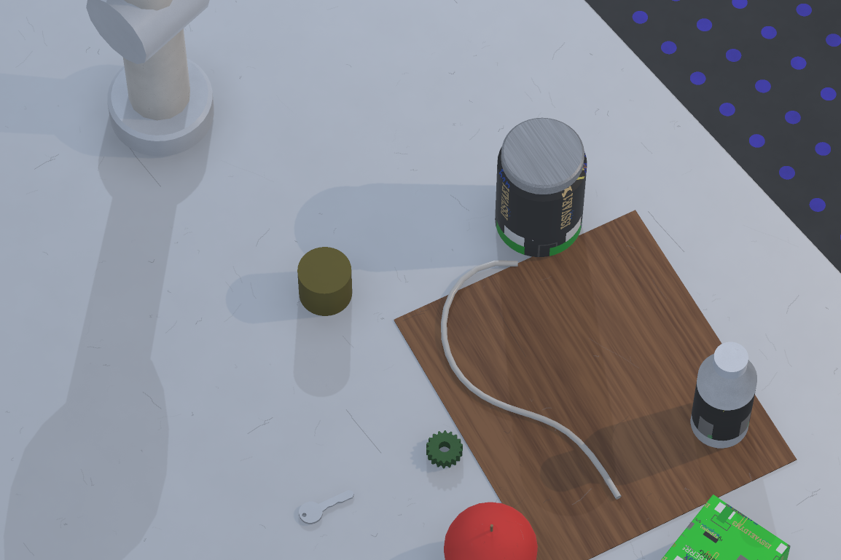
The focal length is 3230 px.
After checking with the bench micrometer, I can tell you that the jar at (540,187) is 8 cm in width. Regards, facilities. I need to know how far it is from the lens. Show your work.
Actual size = 8.0 cm (your figure)
Opposite edges: (496, 185), (585, 189)
Size in the image = √((585 - 496)² + (189 - 185)²) = 89 px
Distance = focal length × actual size / size in the image = 3230 × 8.0 / 89 = 290.3 cm
